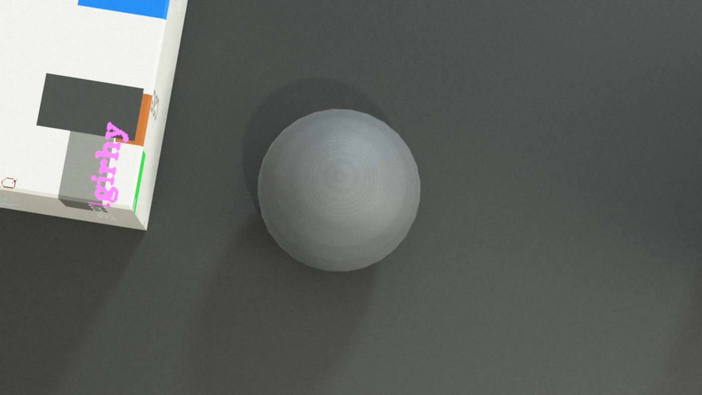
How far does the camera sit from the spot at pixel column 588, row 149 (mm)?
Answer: 400
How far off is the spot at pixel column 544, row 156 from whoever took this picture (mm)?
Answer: 399
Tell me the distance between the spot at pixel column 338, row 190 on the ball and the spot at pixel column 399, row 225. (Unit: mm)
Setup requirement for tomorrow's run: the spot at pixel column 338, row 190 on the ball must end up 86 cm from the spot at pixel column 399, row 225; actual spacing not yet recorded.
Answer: 19
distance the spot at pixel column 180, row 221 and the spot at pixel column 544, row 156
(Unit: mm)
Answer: 96
